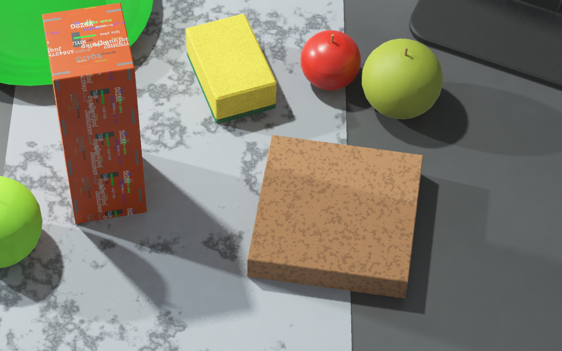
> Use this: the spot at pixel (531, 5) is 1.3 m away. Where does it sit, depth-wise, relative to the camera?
1.3 m
